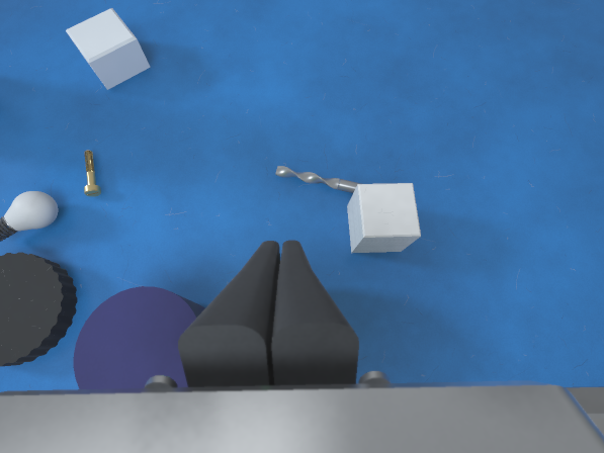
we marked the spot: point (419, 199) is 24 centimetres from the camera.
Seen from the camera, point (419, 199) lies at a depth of 24 centimetres.
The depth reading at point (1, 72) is 25.4 centimetres.
